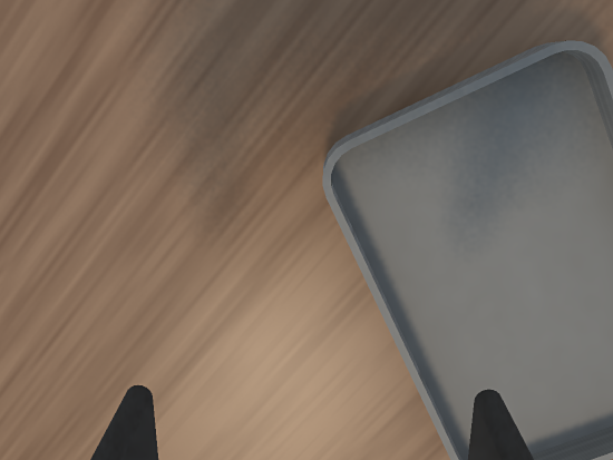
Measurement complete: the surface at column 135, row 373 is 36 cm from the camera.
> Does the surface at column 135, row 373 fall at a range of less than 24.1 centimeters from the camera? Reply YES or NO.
NO
